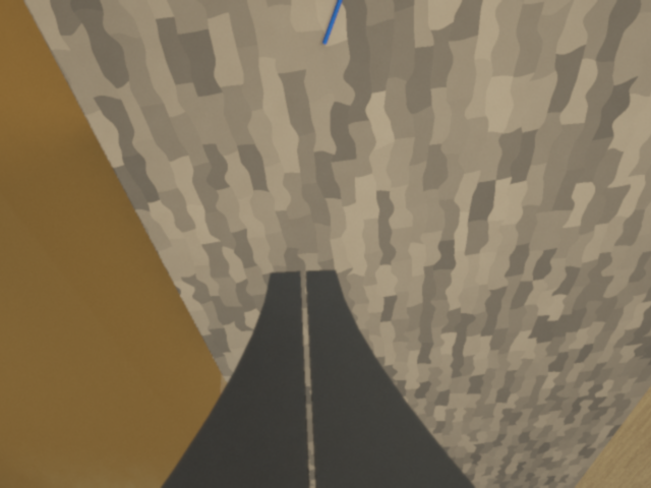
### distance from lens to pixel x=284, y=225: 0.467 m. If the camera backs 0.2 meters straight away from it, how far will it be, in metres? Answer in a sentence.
It works out to 0.667 meters.

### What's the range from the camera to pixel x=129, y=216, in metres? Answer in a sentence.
That's 1.187 meters.

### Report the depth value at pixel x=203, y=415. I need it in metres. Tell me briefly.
1.552 meters.

